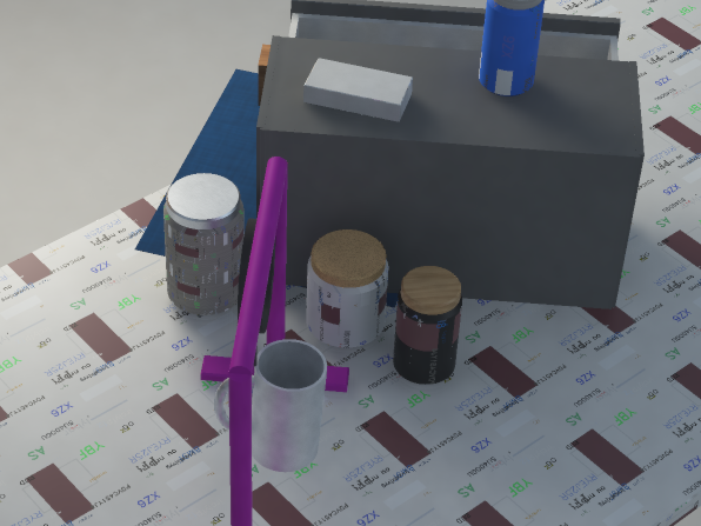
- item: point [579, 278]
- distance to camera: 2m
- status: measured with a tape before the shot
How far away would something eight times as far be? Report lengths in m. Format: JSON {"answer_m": 16}
